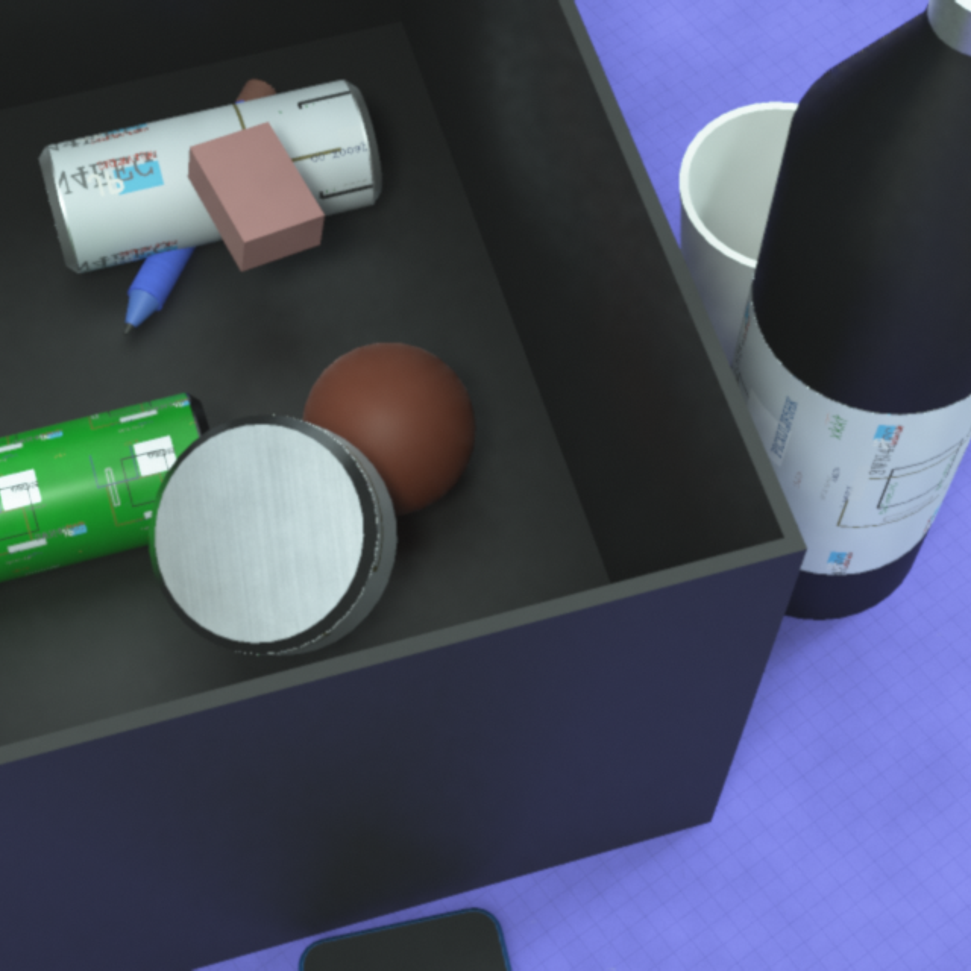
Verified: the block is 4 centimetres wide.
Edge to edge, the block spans 4 centimetres.
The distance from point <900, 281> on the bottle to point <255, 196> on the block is 31 centimetres.
